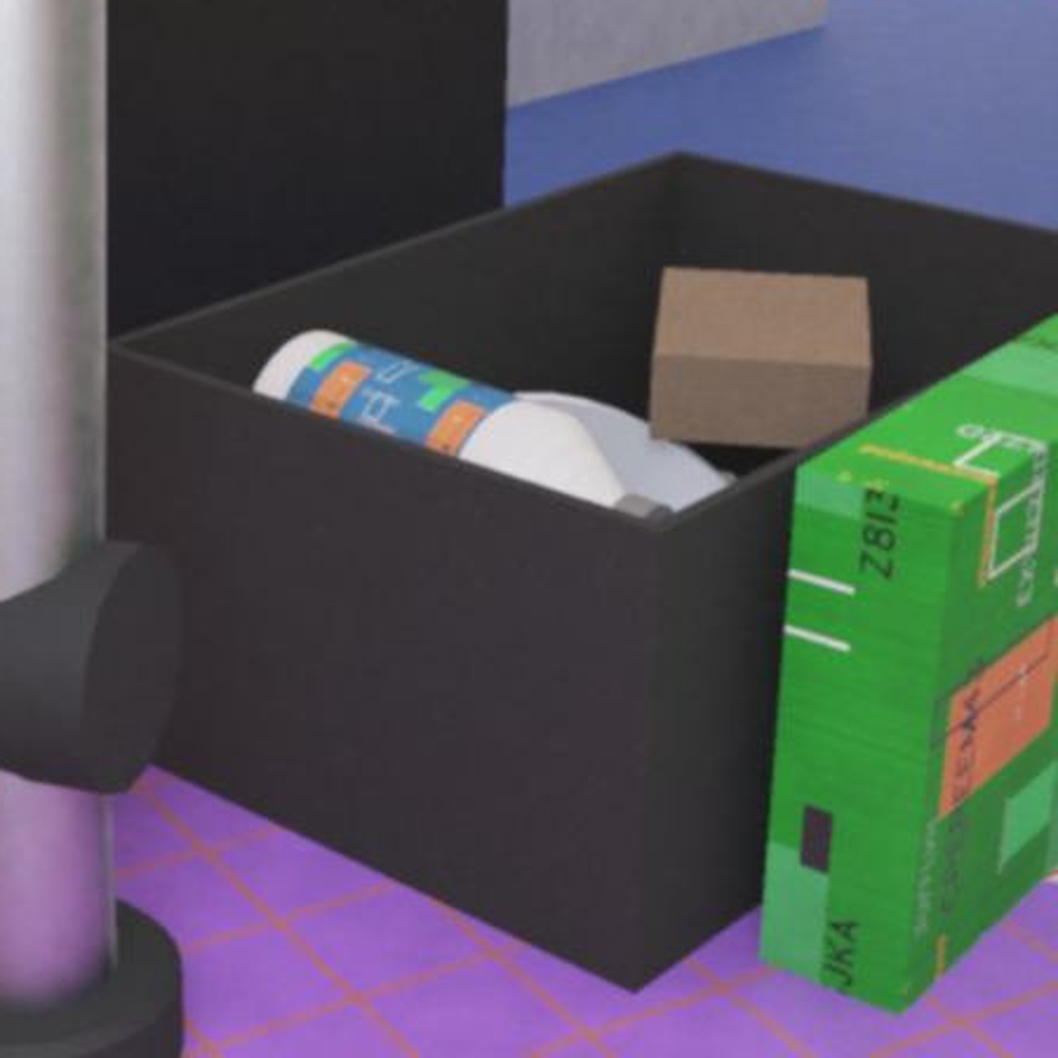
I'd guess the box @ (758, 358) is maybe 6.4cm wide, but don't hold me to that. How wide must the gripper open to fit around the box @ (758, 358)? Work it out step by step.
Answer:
Depth: about 99.8 cm
Edge pixels: (655, 353), (869, 365)
Span in the image = sqrt((869 - 655)^2 + (365 - 353)^2) = 214 px
Focal length: about 2500 px
Actual span = depth * span in the image / focal length = 99.8 * 214 / 2500 = 8.5 cm
